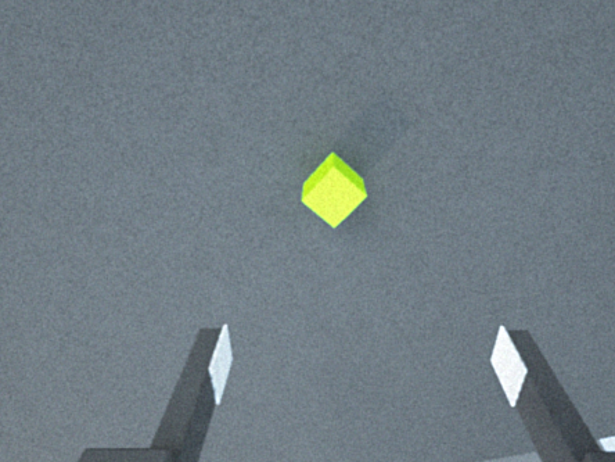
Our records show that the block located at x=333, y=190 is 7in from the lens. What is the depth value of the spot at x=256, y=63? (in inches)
7in
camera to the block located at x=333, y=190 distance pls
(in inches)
7in
